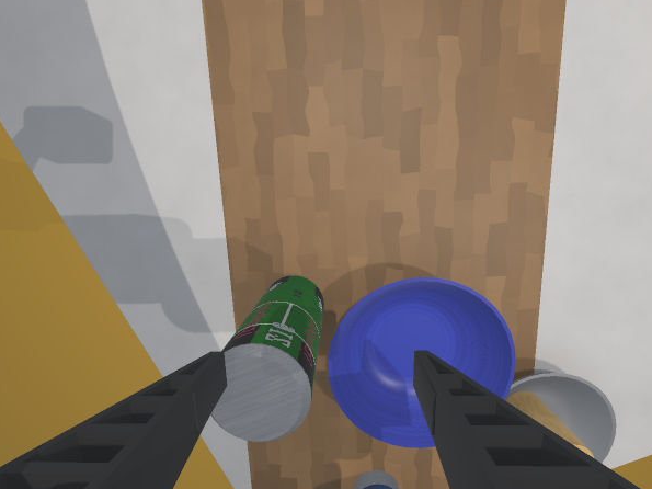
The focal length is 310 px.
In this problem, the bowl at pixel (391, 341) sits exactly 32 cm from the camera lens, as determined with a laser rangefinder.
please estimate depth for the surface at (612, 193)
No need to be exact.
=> The camera is 29 cm from the surface at (612, 193).
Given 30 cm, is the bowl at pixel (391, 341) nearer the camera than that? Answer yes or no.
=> No
